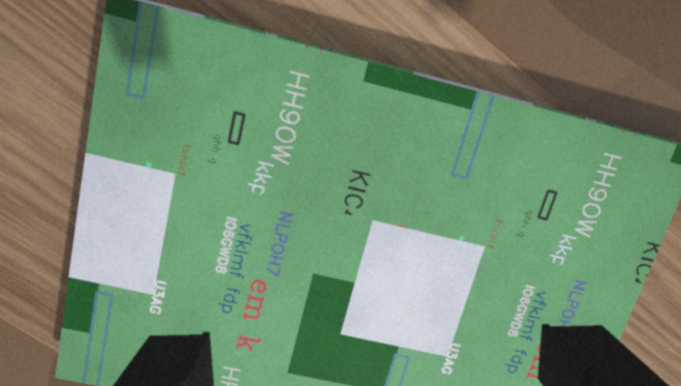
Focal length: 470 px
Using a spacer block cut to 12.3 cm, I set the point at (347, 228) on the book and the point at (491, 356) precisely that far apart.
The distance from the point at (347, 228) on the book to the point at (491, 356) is 12.3 cm.
